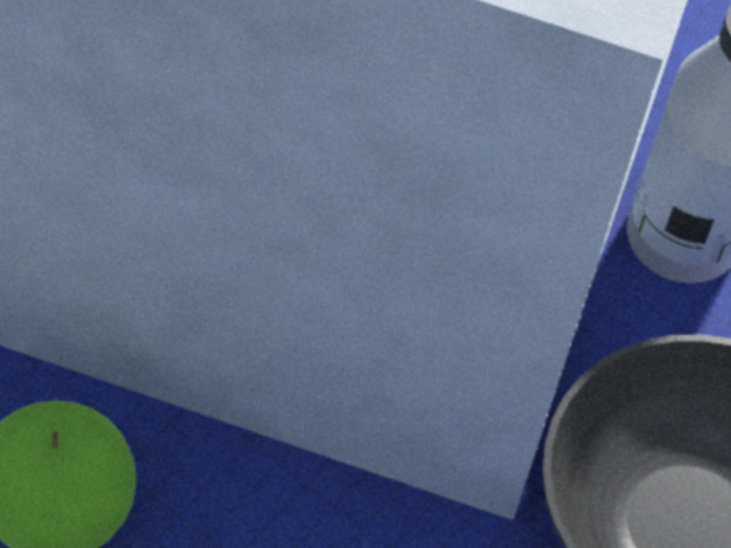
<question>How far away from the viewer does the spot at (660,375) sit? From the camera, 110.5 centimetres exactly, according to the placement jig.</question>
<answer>110.5 centimetres</answer>
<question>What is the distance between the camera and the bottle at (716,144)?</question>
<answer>~107.2 centimetres</answer>
